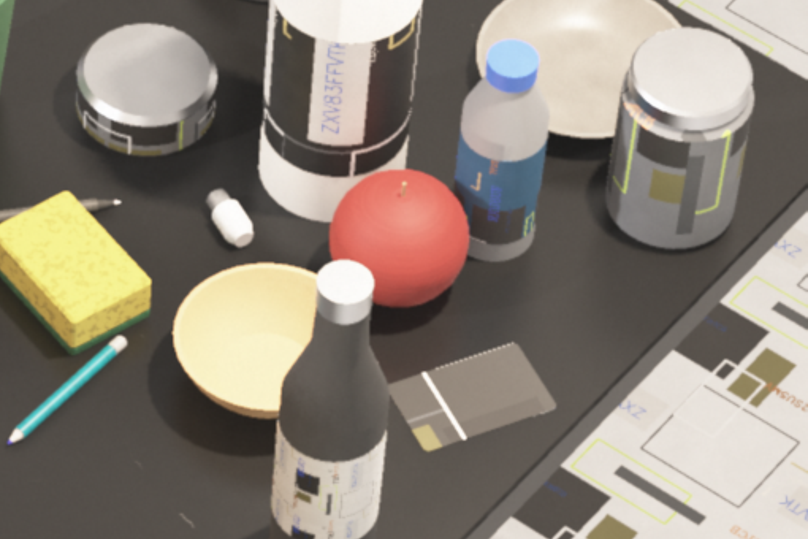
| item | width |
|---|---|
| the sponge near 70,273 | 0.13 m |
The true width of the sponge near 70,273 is 0.13 m.
